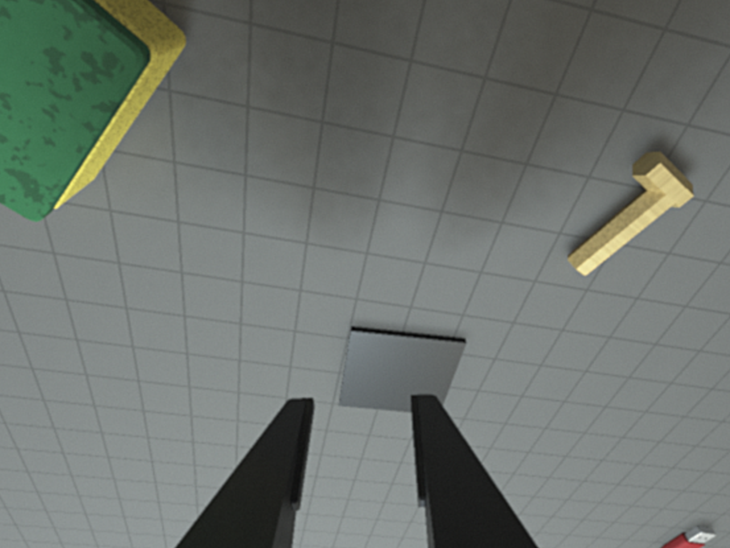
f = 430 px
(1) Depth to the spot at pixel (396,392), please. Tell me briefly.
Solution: About 0.195 m from the camera.
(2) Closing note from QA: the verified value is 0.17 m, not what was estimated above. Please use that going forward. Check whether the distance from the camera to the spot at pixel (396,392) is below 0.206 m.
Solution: yes
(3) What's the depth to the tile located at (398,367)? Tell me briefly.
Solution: 0.161 m from the camera.
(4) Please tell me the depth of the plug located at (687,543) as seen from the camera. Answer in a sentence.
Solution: The camera is 0.241 m from the plug located at (687,543).
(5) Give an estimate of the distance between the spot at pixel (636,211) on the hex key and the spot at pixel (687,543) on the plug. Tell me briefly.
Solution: Straight line: 0.236 m.
